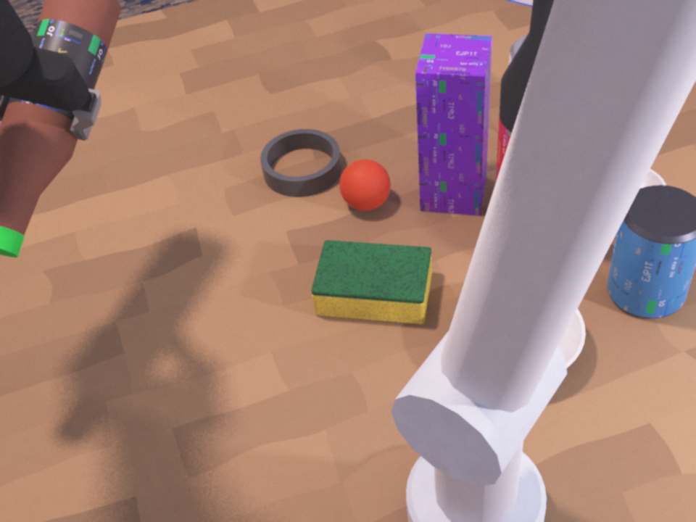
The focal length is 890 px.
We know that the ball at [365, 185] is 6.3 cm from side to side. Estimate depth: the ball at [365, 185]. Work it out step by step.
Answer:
Physical span ≈ 6.3 cm (given)
Edges: (342, 173), (387, 196)
Apparent span = √((387 - 342)² + (196 - 173)²) = 51 px
Depth = focal length · physical span / apparent span = 890 · 6.3 / 51 = 109.9 cm
